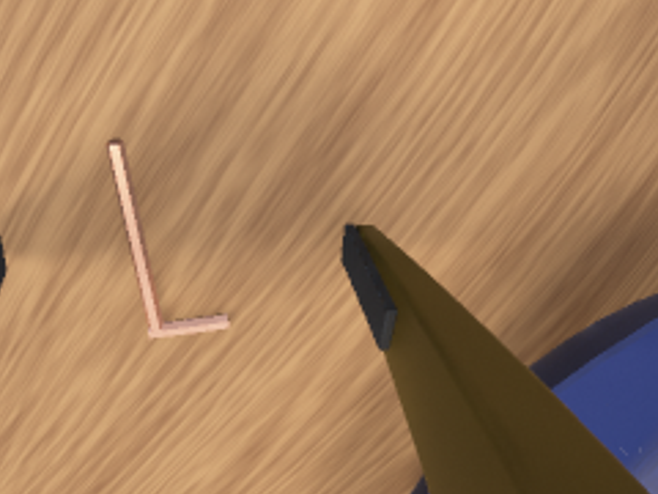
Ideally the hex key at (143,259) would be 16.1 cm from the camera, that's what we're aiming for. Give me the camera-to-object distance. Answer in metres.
0.124
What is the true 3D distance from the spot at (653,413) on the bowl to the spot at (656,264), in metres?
0.063
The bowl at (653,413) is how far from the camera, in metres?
0.197
